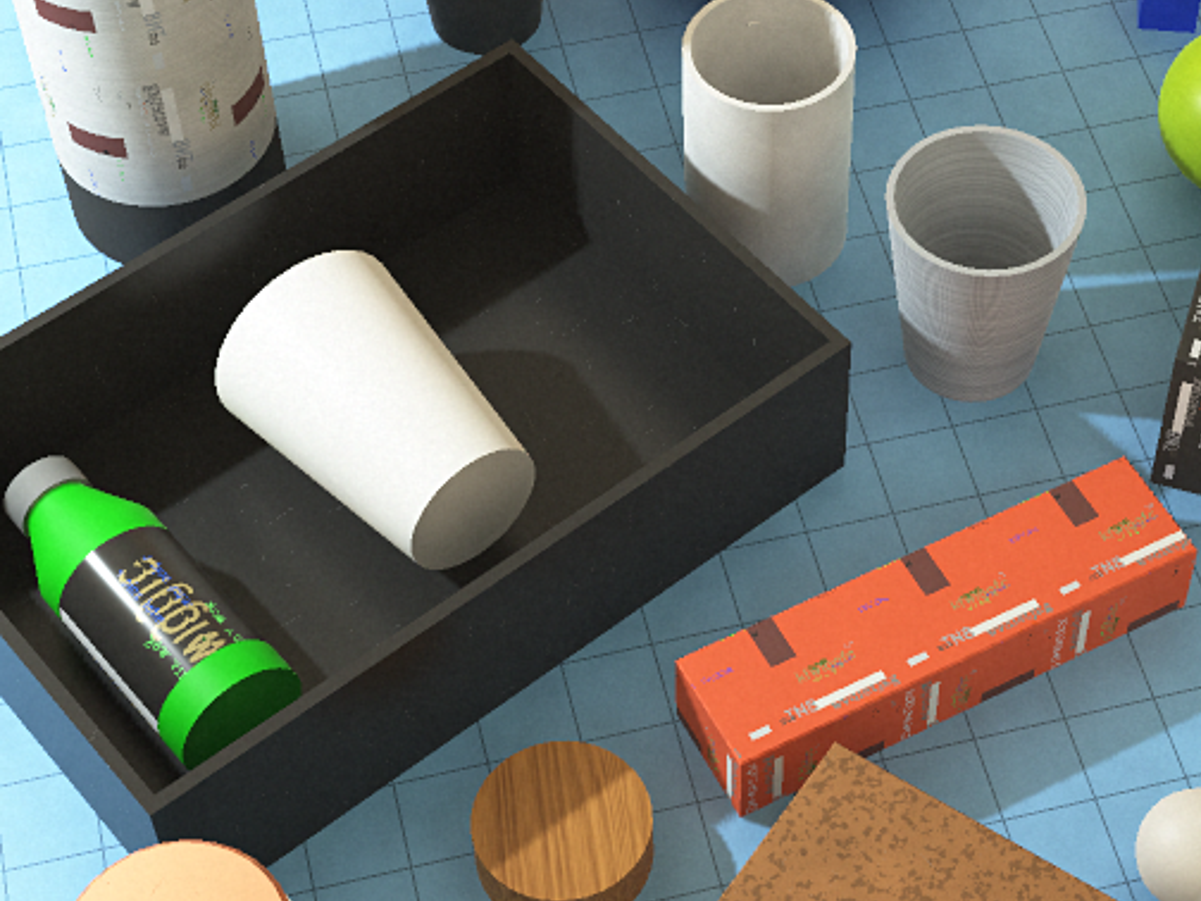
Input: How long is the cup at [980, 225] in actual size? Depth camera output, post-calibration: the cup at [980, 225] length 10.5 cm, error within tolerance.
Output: 10.5 cm
